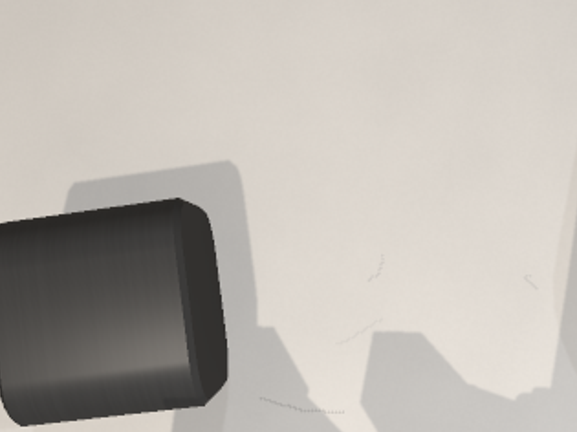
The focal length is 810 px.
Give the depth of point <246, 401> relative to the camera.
It's about 18.9 cm away.

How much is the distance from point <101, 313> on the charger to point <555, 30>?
About 12.1 cm, straight-line.

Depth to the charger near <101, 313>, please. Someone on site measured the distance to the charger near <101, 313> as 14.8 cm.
14.8 cm.

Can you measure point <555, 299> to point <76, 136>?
Straight line: 11.9 cm.

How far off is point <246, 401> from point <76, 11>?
It comes to 10.3 cm.

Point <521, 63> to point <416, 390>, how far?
I get 7.9 cm.

